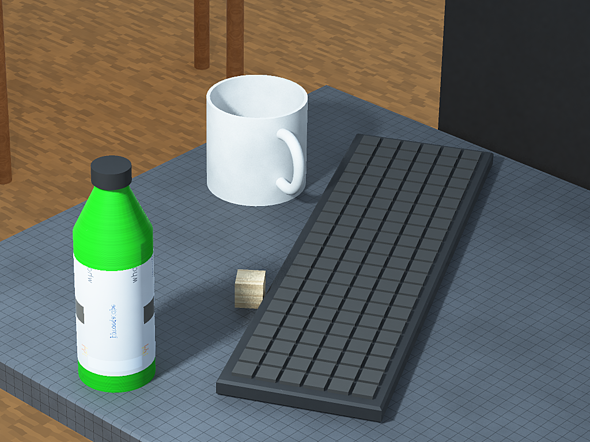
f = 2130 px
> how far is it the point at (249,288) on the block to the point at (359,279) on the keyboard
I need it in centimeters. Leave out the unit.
9
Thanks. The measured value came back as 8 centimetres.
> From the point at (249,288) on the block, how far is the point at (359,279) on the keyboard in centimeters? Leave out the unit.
8
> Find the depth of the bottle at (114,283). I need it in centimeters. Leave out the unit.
138
